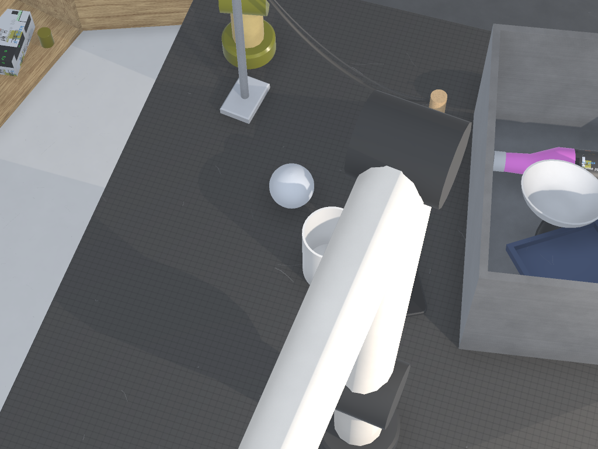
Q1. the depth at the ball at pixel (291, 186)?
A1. 1.6 meters

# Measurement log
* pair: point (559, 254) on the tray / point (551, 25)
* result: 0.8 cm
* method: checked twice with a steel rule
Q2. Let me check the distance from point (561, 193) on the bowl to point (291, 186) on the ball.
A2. 0.4 meters

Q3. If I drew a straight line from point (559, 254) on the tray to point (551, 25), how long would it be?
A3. 0.8 cm can't be right. It looks like about 0.8 meters.

